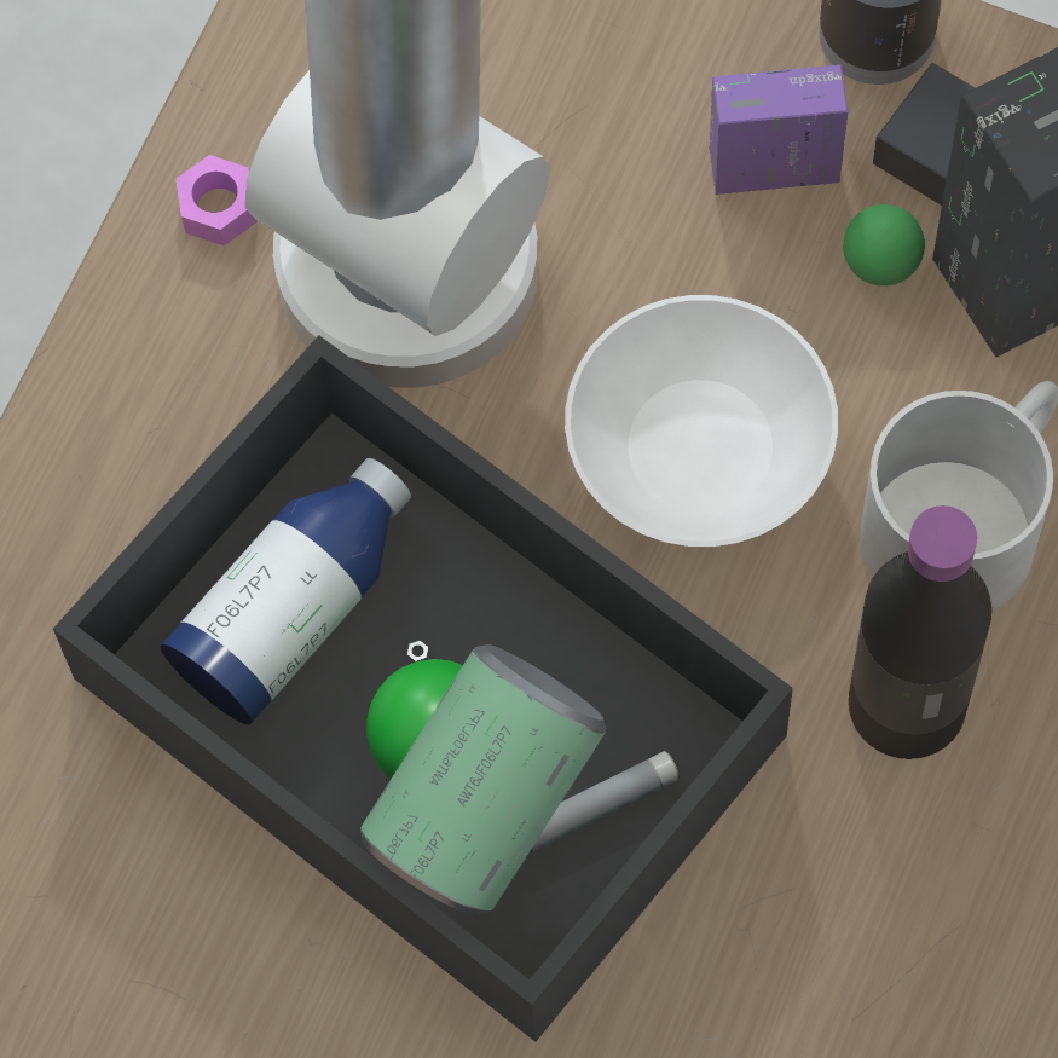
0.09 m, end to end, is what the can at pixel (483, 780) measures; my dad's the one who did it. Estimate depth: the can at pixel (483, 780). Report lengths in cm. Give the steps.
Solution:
Physical span: about 9.0 cm (given)
Edge pixels: (414, 886), (548, 676)
Apparent span = sqrt((548 - 414)^2 + (886 - 676)^2) = 249 px
Focal length: about 3720 px
Depth = focal length * physical span / apparent span = 3720 * 9.0 / 249 = 134.5 cm
